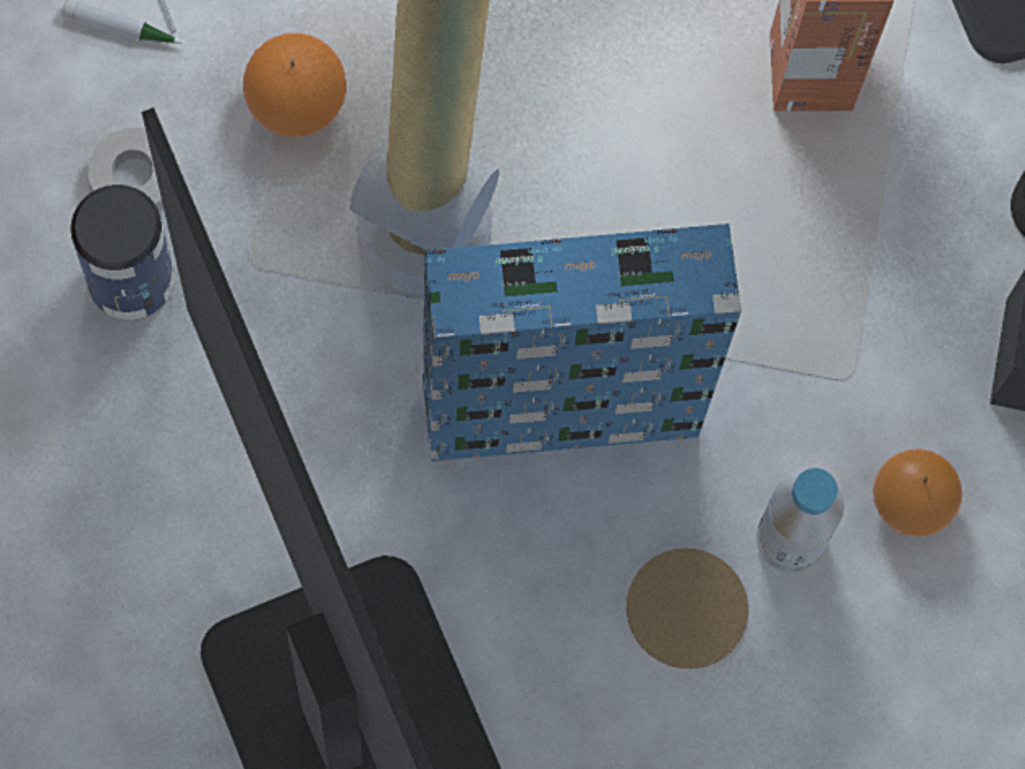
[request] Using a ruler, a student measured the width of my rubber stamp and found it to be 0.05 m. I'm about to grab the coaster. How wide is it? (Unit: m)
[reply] 0.09 m
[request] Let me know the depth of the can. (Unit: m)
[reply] 2.05 m
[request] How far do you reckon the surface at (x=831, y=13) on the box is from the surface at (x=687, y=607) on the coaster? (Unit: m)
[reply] 0.44 m
